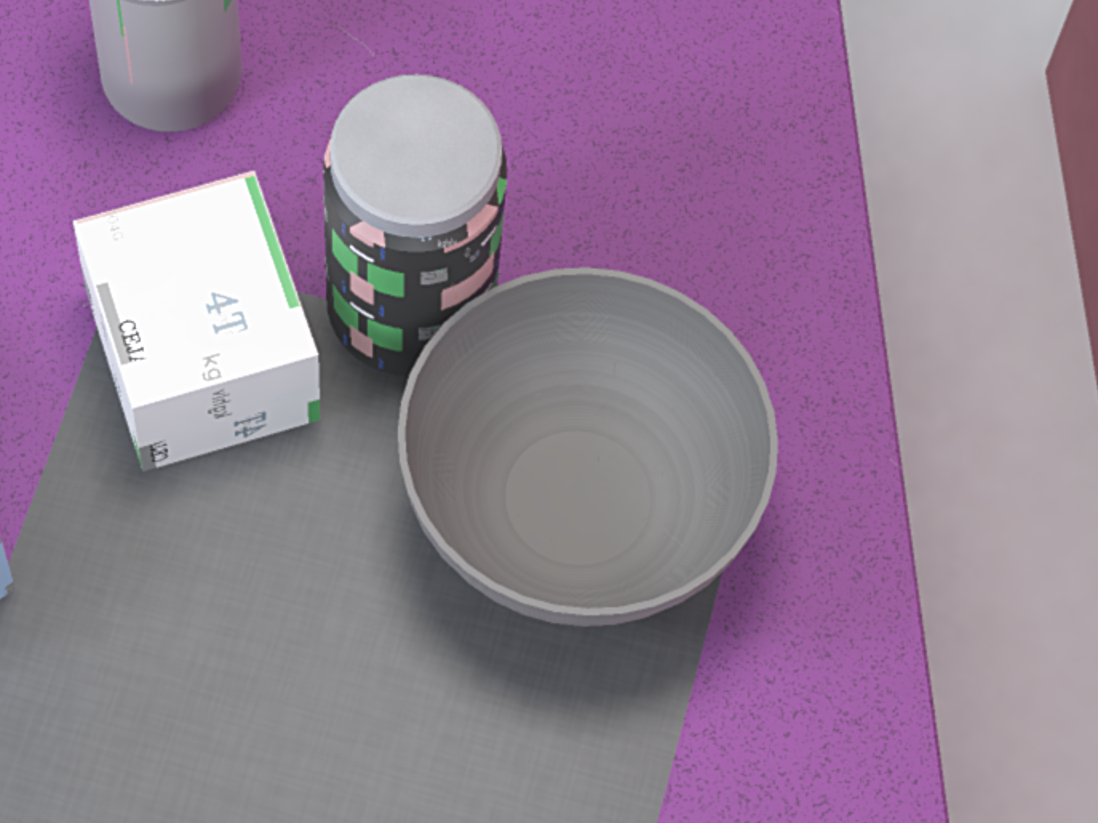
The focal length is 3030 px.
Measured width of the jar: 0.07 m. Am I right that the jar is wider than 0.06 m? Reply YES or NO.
YES
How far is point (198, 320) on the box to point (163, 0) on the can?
~0.13 m
